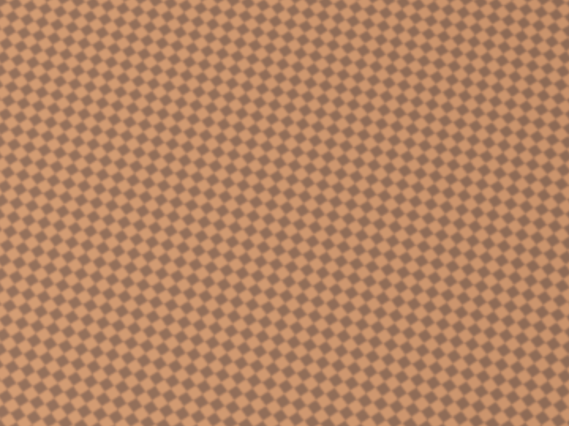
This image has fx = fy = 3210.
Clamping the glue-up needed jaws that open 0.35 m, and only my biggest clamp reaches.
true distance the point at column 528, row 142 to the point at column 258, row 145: 0.22 m.
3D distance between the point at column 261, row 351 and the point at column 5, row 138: 0.28 m.
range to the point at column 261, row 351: 2.53 m.
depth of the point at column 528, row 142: 2.61 m.
